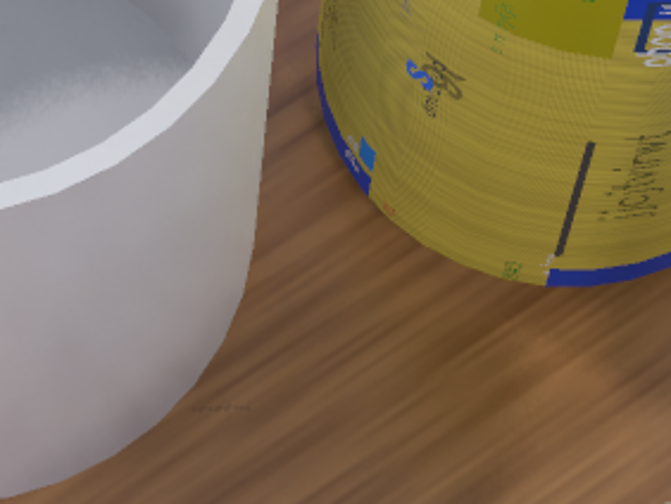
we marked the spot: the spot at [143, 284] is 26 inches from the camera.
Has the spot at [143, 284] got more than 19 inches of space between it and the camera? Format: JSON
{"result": true}
